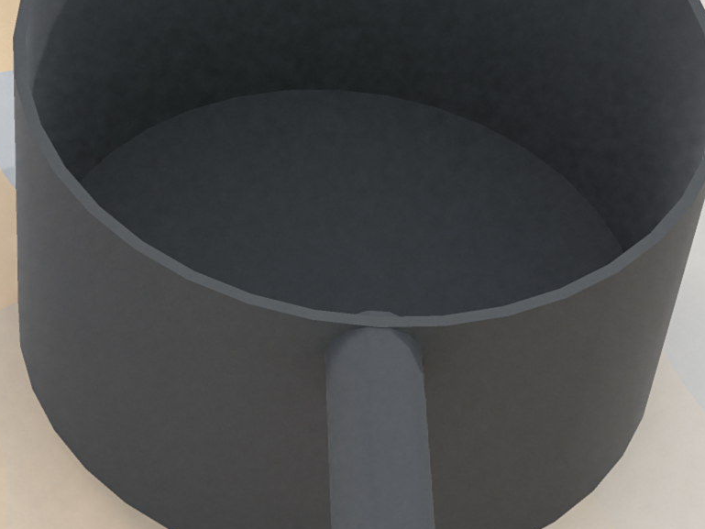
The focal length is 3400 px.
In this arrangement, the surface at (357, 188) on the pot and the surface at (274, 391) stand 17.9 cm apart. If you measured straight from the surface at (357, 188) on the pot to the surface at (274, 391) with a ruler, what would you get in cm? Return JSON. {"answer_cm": 17.9}
